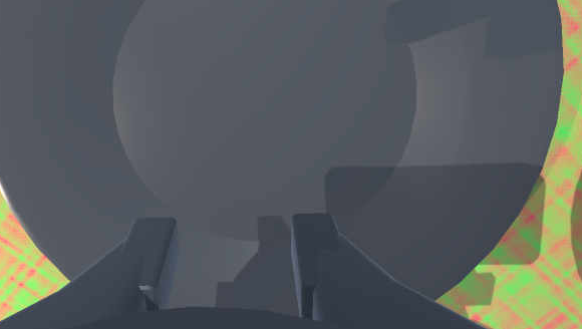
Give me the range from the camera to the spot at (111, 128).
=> 18.2 centimeters
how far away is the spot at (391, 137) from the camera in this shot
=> 19 centimeters
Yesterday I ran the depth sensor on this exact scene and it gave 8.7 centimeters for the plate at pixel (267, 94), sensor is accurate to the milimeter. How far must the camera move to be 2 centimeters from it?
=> 6.7 centimeters
